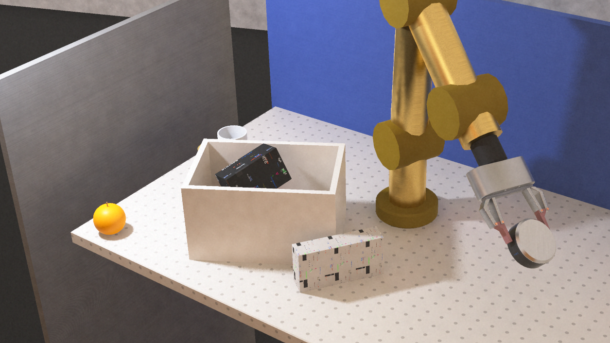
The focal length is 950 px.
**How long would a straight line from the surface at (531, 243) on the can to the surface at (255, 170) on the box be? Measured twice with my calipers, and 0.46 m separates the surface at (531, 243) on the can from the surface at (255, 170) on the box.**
0.46 m

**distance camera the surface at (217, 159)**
1.64 m

